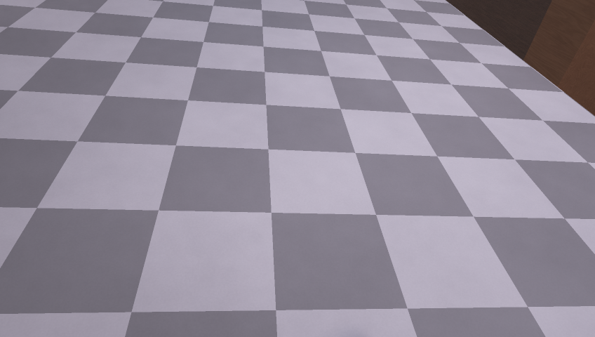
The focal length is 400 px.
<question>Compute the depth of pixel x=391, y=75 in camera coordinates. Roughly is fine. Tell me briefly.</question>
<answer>34 cm, roughly.</answer>
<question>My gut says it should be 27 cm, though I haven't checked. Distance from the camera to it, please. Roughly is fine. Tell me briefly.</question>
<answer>Roughly 34 cm.</answer>
